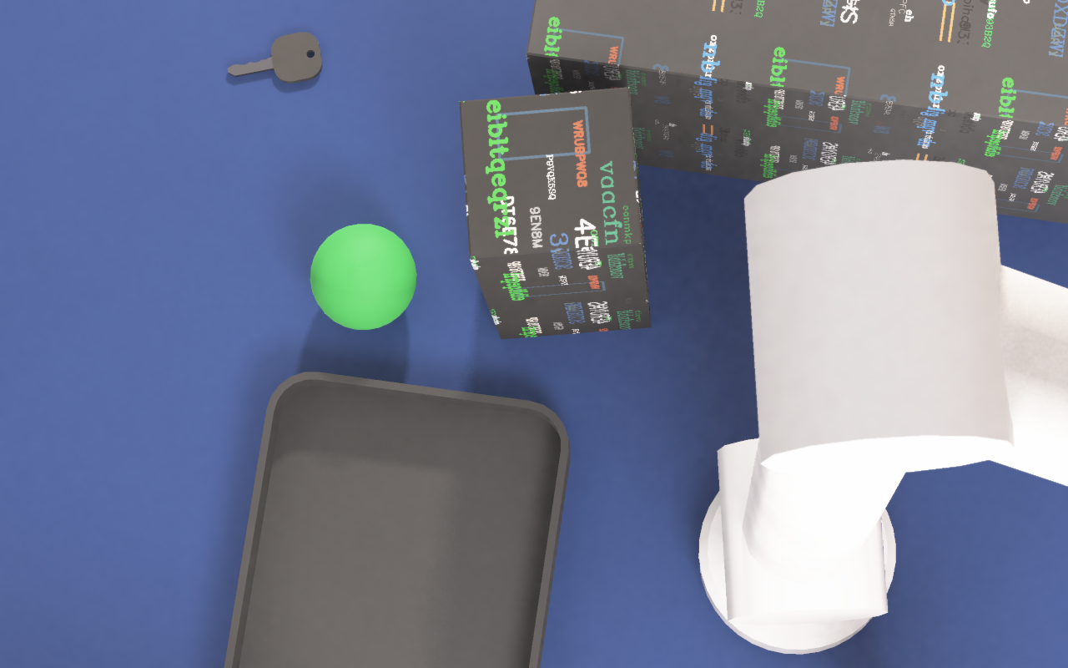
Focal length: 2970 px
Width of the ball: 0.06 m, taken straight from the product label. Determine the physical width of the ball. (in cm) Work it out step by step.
Actual size = 6.0 cm, as given
No estimate is needed, so the answer is 6.0 cm.
